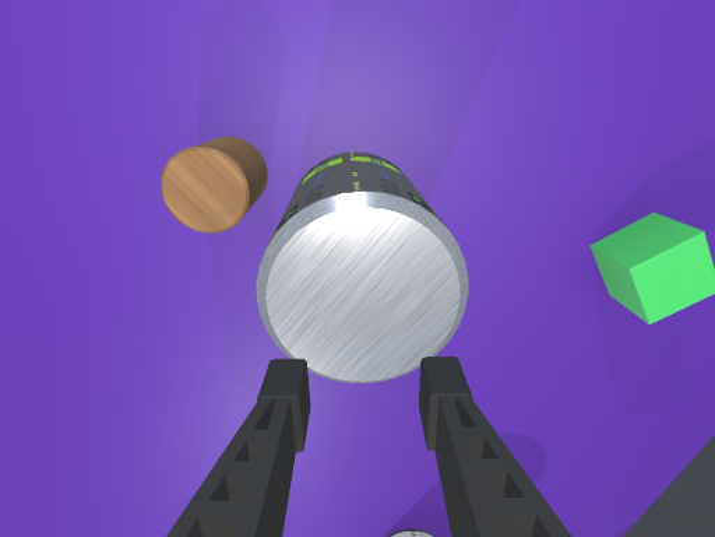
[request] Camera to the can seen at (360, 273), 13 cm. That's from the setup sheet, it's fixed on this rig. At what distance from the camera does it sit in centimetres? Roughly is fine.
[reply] The range from the camera to the can seen at (360, 273) is 13 cm.
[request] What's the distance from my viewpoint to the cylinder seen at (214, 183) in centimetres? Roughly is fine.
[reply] Seen from the camera, the cylinder seen at (214, 183) lies at a depth of 17 cm.
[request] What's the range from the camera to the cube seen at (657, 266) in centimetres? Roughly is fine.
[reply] The z-distance from the camera to the cube seen at (657, 266) is 21 cm.
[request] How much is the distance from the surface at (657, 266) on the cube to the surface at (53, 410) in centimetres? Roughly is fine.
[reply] In the real scene, the surface at (657, 266) on the cube and the surface at (53, 410) are separated by 37 cm, point to point.
